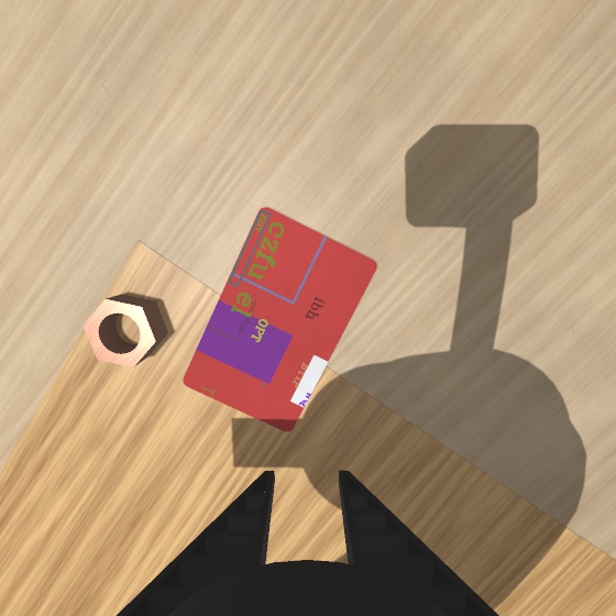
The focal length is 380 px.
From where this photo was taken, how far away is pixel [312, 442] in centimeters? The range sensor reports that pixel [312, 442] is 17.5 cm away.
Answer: 17.5 cm
